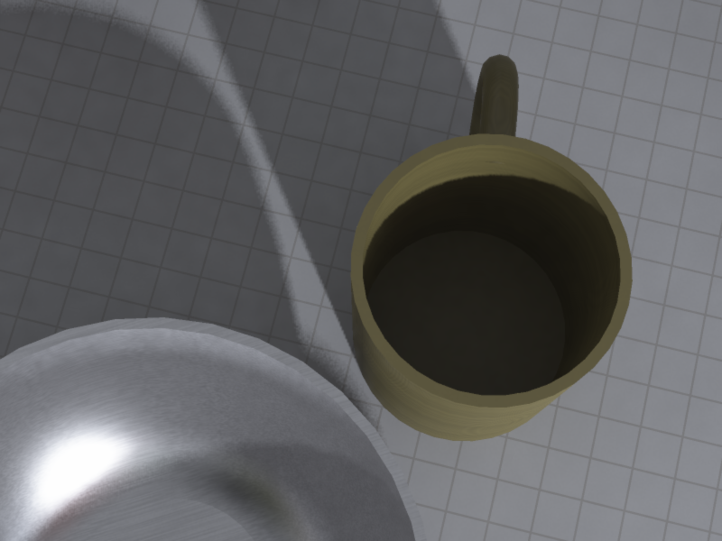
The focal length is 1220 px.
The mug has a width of 7.1 centimeters.
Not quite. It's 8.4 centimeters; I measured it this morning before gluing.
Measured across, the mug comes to 8.4 centimeters.
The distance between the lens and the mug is 46.9 centimeters.
